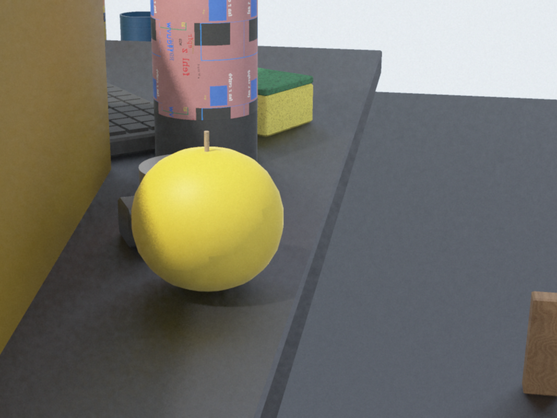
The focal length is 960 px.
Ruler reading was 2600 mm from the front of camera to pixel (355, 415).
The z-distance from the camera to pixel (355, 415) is 2600 mm.
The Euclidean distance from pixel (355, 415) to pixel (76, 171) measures 1971 mm.
